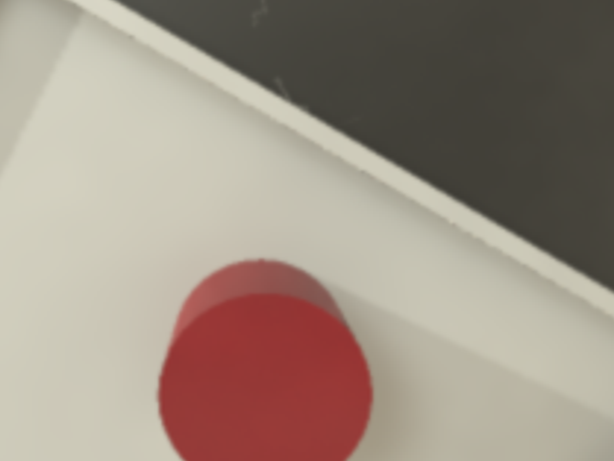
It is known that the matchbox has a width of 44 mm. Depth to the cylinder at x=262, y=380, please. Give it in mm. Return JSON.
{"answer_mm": 167}
